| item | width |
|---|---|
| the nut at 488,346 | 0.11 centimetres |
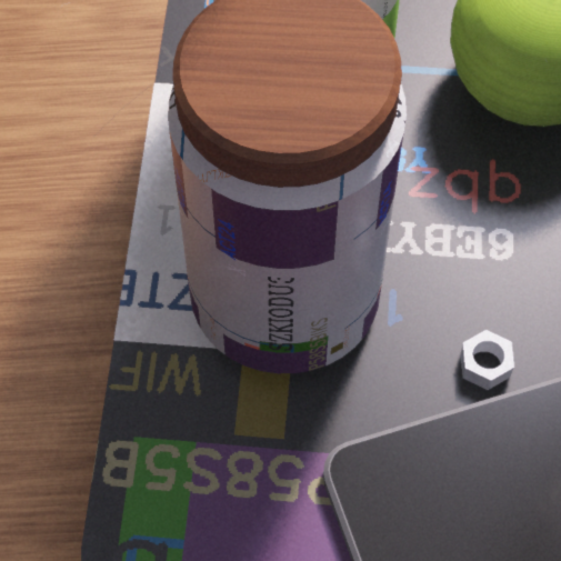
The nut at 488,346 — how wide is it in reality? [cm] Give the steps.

0.11 centimetres can't be right, so I'll go by the picture.
Depth ≈ 44.4 cm
Edges: (461, 348), (512, 370)
Size in the image = √((512 − 461)² + (370 − 348)²) = 56 px
Focal length ≈ 1330 px
Actual size = depth × size in the image / focal length = 44.4 × 56 / 1330 = 1.9 cm
